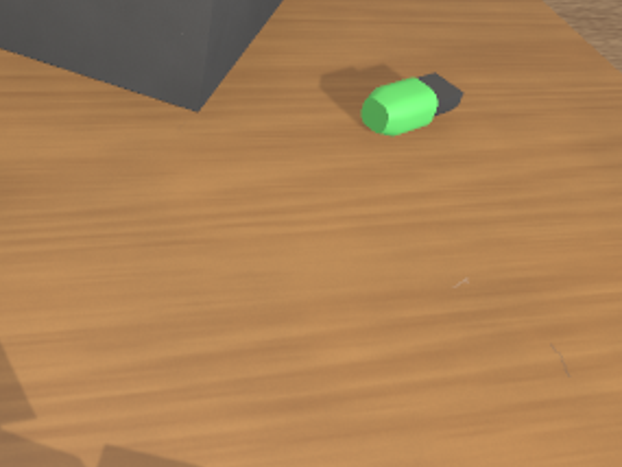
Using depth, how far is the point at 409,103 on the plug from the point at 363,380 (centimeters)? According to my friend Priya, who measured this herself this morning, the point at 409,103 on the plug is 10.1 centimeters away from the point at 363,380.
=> 10.1 centimeters.
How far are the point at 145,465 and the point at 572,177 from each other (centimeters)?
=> About 16.8 centimeters.
